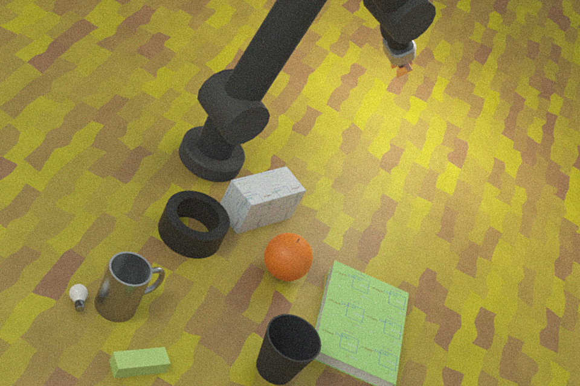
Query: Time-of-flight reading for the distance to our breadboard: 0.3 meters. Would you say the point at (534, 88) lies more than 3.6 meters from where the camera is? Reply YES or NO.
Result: NO
